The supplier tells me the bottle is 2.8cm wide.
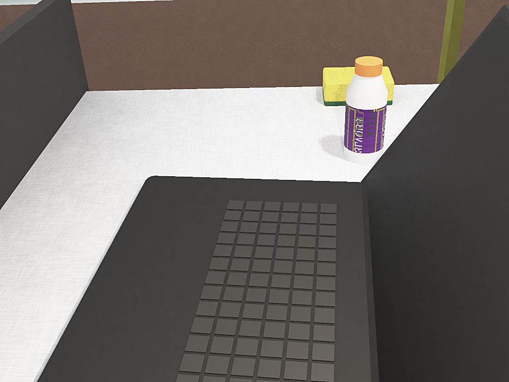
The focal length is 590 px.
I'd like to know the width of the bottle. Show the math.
Real size = 2.8 cm (as stated)
So the width is 2.8 cm.
